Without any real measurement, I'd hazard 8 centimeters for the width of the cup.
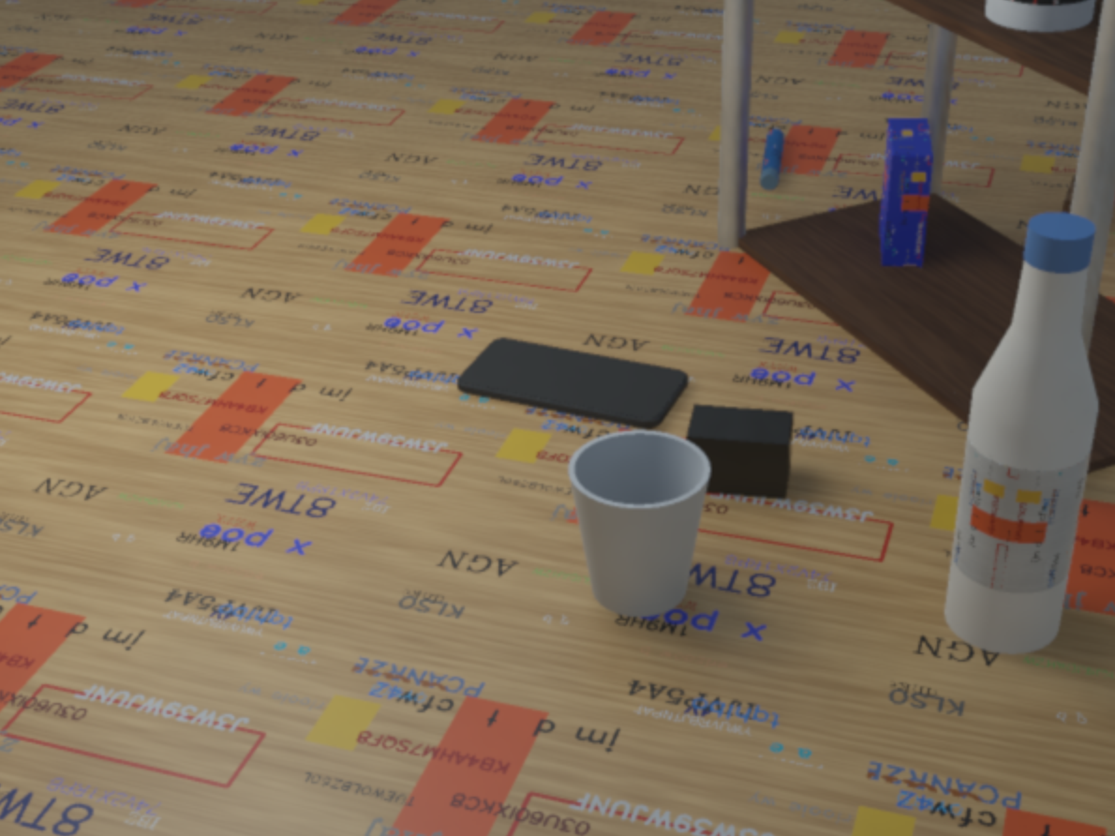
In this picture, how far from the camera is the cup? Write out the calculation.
Real size ≈ 6.2 cm
Edge pixels: (579, 523), (698, 523)
Size in pixels = 698 - 579 = 119 px
Focal length ≈ 1630 px
Depth = focal length · real size / size in pixels = 1630 · 6.2 / 119 = 84.9 cm
